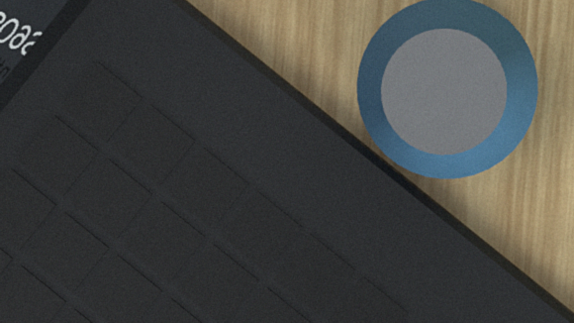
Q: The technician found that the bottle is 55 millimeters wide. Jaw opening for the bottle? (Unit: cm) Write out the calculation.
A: Real span ≈ 5.5 cm (your figure)
Answer: 5.5 cm
